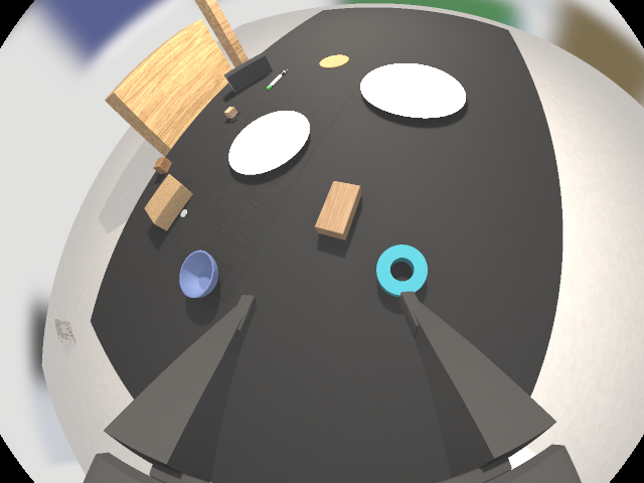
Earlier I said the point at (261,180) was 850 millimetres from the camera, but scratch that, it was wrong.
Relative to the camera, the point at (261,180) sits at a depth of 431 millimetres.
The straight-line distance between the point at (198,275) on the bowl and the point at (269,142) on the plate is 307 millimetres.
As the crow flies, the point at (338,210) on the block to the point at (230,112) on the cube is 454 millimetres.
